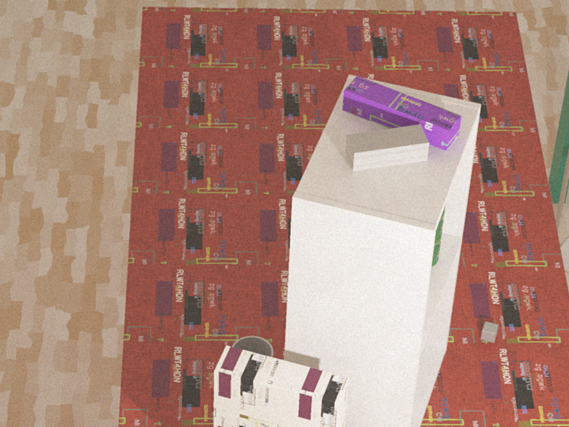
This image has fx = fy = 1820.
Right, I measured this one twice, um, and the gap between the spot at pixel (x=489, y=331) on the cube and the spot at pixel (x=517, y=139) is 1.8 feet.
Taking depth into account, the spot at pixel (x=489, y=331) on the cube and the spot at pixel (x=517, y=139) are 1.8 feet apart.
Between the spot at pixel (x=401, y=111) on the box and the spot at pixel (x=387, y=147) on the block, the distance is 0.3 feet.
